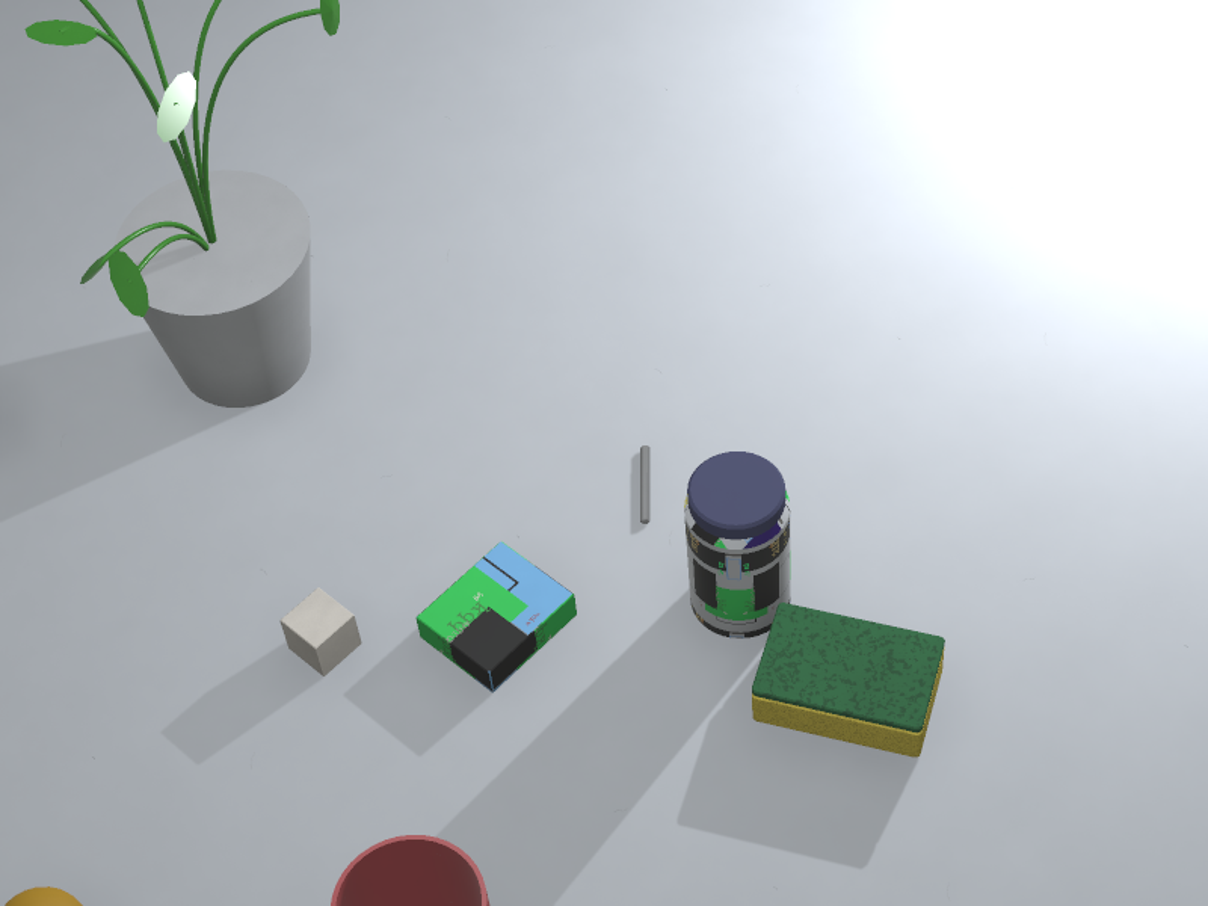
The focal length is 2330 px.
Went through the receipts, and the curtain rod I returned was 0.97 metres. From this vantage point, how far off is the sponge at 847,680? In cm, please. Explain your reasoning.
True size ≈ 8.0 cm
Edges: (833, 737), (860, 619)
Size in pixels = √((860 − 833)² + (737 − 619)²) = 121 px
Depth = focal length × true size / size in pixels = 2330 × 8.0 / 121 = 154.0 cm
